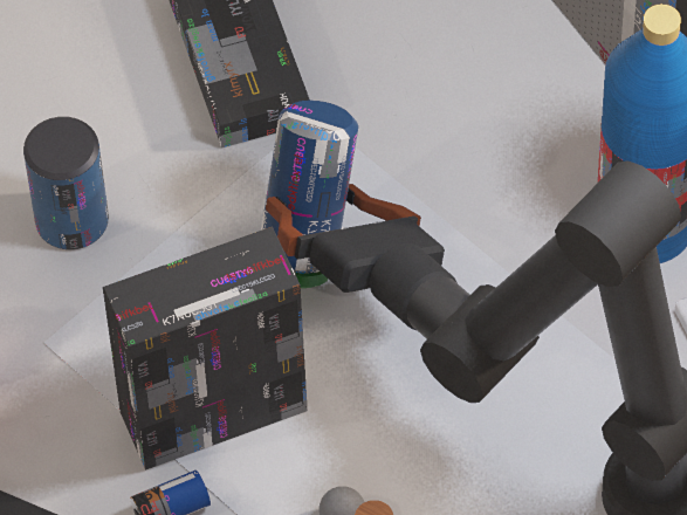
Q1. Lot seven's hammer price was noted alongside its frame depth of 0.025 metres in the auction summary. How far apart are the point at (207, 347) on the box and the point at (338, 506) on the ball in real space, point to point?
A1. Approximately 0.18 metres.

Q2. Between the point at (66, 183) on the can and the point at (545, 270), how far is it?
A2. Approximately 0.51 metres.

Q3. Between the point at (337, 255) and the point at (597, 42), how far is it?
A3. Approximately 0.6 metres.

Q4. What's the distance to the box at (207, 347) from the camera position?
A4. Approximately 3.2 metres.

